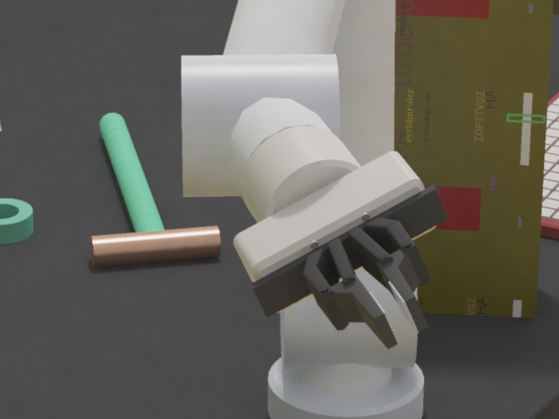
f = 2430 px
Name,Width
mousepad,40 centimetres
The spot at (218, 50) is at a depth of 256 centimetres.
